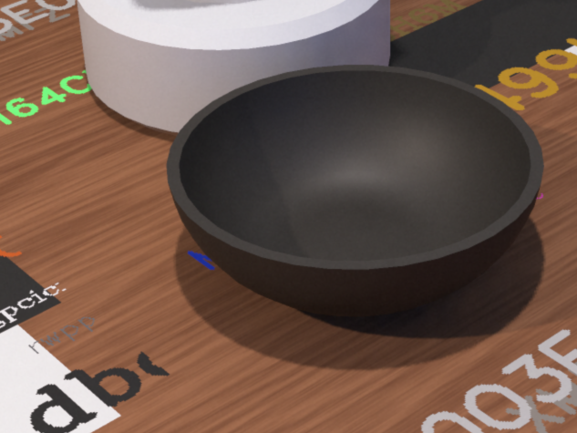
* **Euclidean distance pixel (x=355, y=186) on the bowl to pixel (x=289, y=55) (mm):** 42
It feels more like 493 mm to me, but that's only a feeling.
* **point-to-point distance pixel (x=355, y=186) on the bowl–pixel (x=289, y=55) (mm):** 42
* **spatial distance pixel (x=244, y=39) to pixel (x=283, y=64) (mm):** 13
